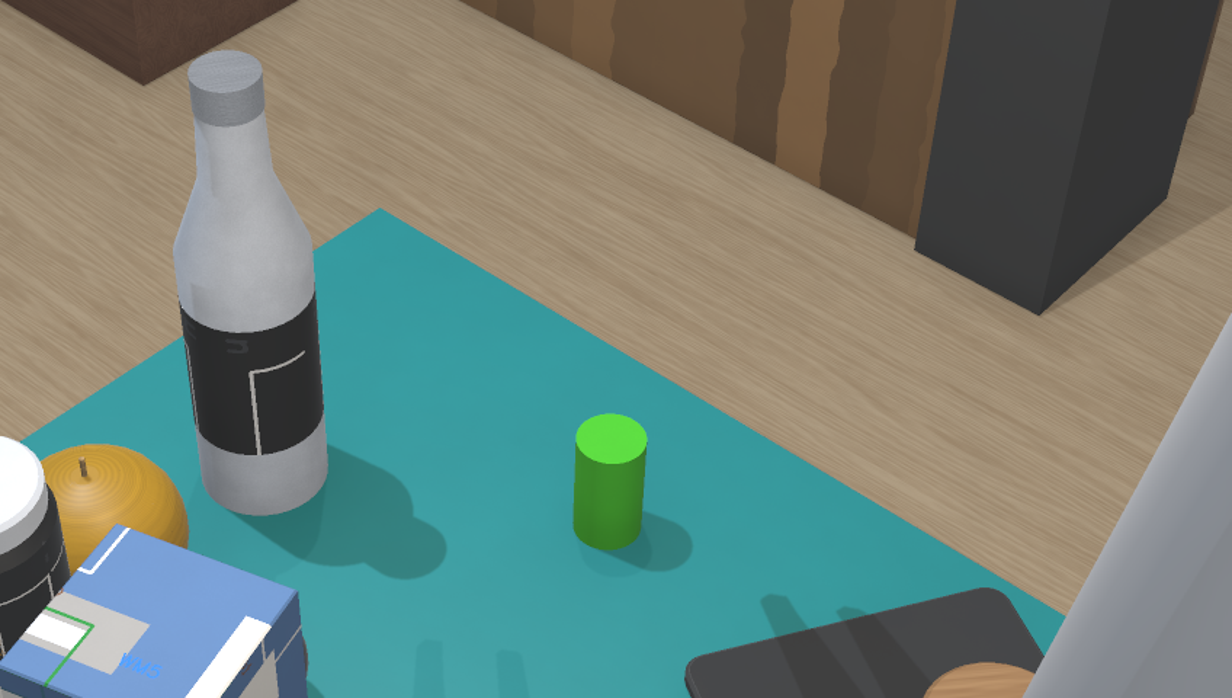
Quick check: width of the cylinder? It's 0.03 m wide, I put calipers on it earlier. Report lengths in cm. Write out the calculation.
True size: about 3.0 cm, as given
Answer: 3.0 cm
